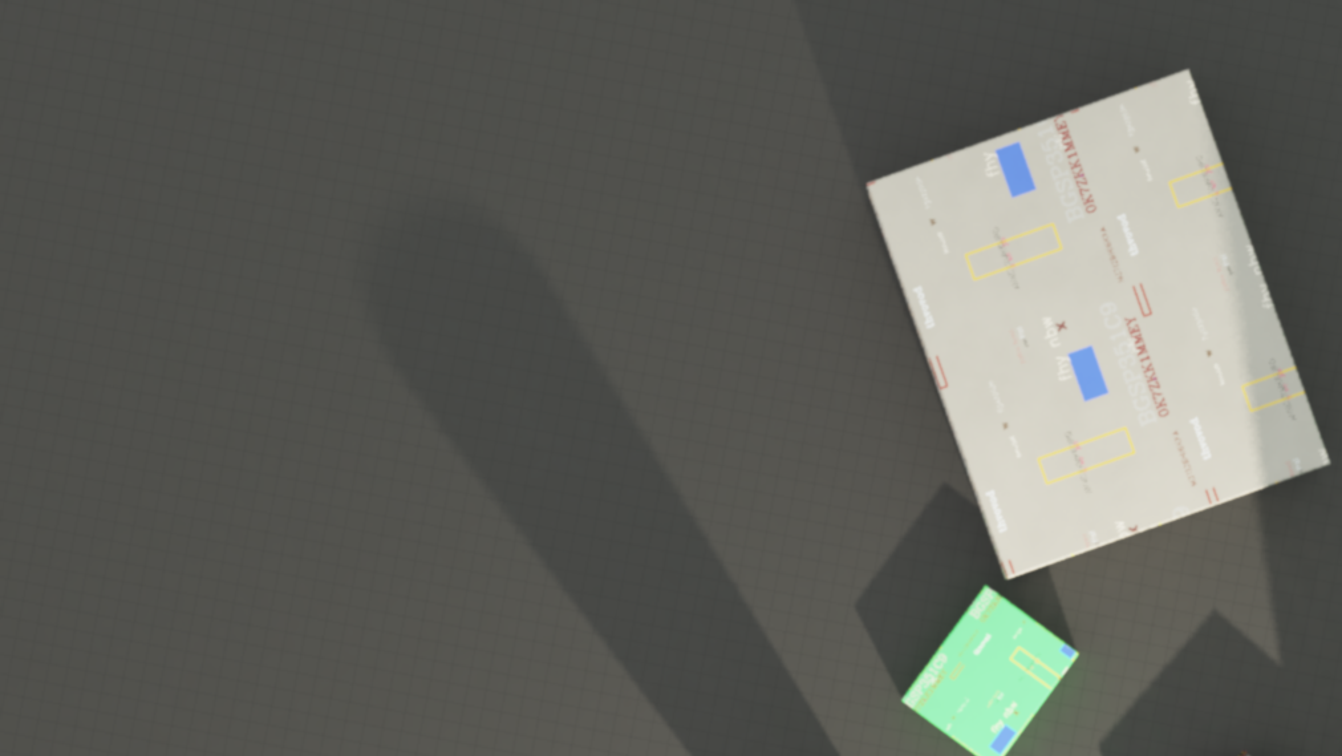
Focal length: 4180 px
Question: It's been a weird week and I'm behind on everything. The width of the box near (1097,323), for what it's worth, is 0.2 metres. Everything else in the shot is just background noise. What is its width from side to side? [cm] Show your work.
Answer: Actual span = 20.0 cm (given)
There's nothing to calculate: the width is 20.0 cm.
